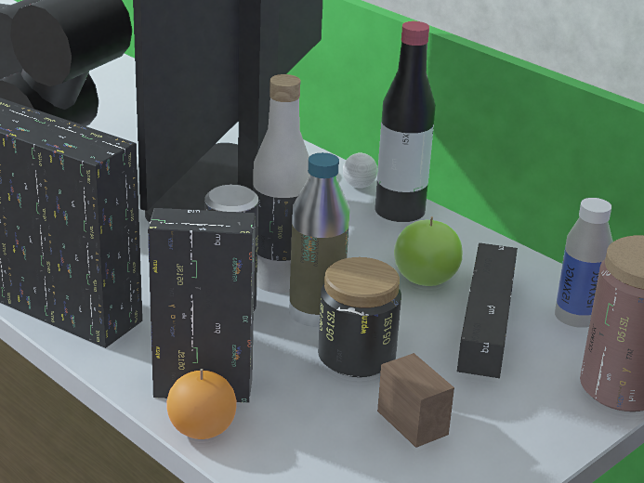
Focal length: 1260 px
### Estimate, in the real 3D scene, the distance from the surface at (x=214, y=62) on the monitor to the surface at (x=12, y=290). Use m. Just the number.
0.319

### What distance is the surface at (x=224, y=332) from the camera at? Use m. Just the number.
1.135

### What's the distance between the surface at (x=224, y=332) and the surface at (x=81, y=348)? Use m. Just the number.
0.183

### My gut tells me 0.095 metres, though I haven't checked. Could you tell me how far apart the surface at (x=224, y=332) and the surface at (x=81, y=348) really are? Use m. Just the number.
0.183

